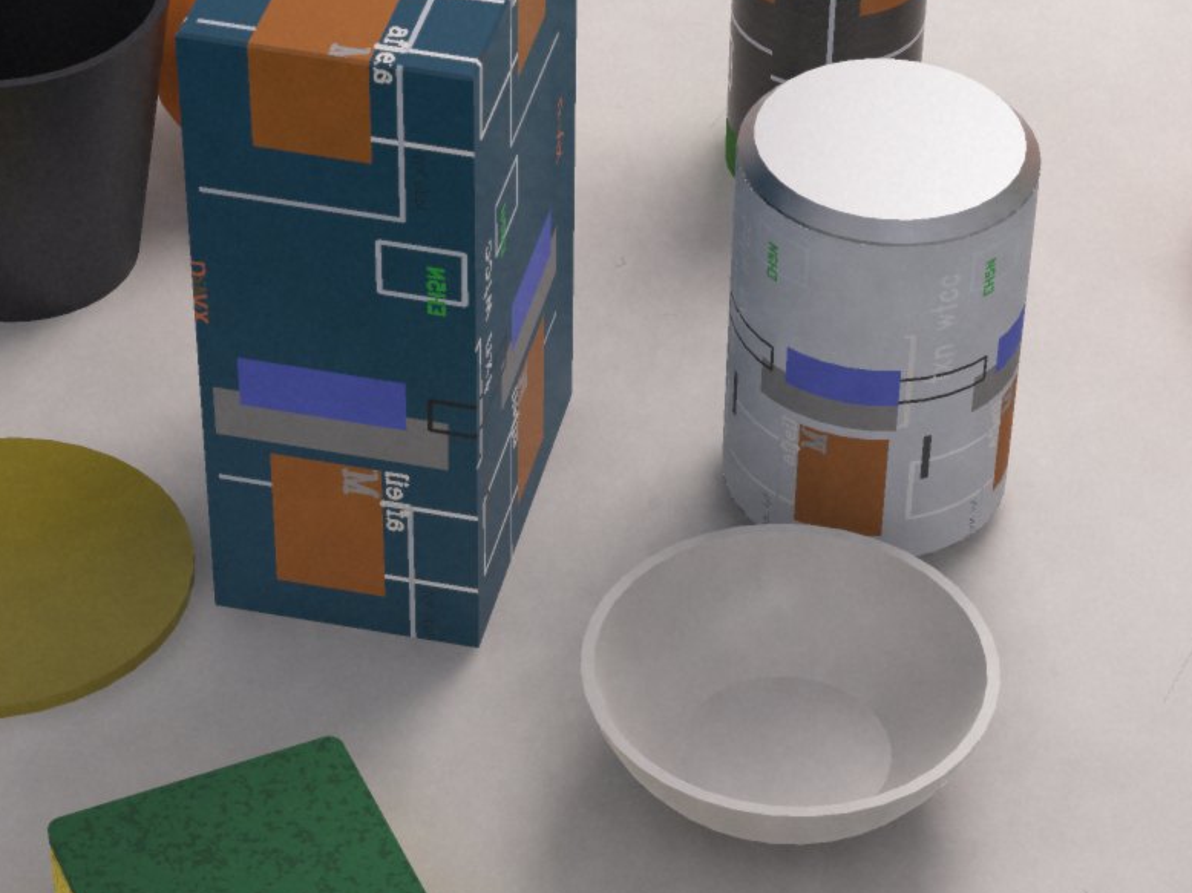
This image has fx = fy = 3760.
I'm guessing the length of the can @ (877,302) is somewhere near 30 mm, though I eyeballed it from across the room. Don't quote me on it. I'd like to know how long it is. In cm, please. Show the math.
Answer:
Distance ≈ 93.5 cm
Endpoints: (848, 530), (899, 60)
Size in the image = sqrt((899 - 848)^2 + (530 - 60)^2) = 473 px
Actual size = distance * size in the image / focal length = 93.5 * 473 / 3760 = 11.8 cm
